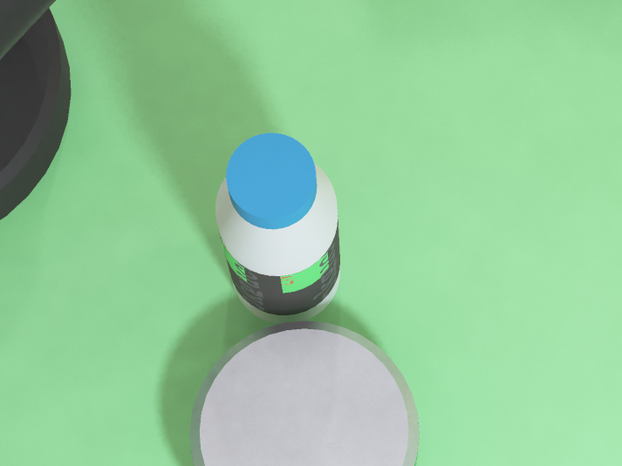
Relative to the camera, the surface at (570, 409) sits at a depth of 76.4 centimeters.
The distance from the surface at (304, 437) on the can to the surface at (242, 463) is 2.5 centimeters.
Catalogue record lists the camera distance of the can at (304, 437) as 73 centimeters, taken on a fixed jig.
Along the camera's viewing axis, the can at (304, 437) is 73 centimeters out.
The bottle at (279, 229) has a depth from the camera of 67.6 centimeters.
